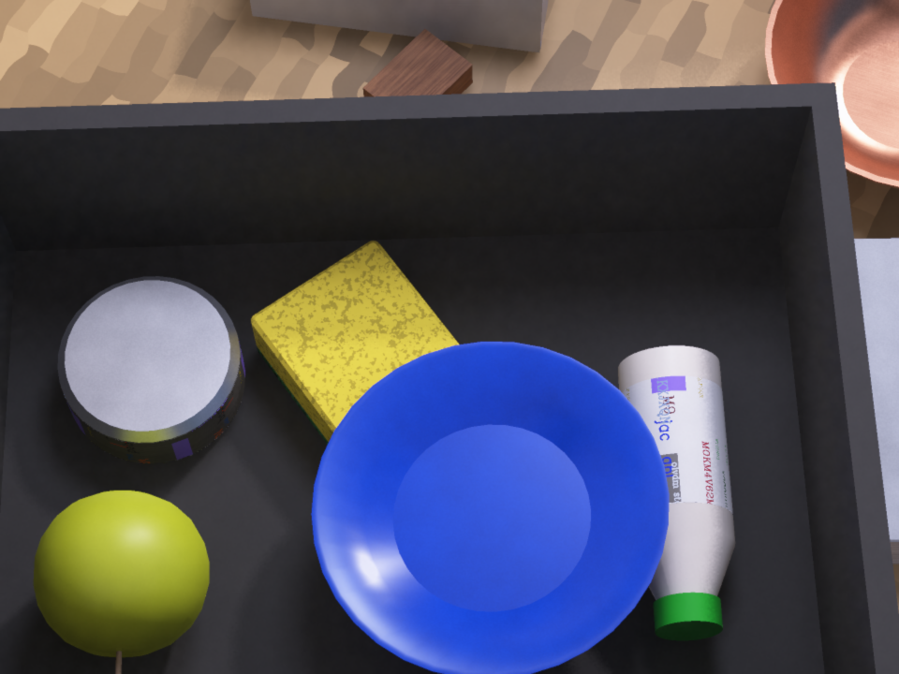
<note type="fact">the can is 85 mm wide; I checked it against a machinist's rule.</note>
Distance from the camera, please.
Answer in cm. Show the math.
Actual size ≈ 8.5 cm (your figure)
Opposite edges: (67, 403), (237, 336)
Size in the image = √((237 - 67)² + (403 - 336)²) = 183 px
Focal length ≈ 2190 px
Distance from the camera = focal length · actual size / size in the image = 2190 · 8.5 / 183 = 101.7 cm
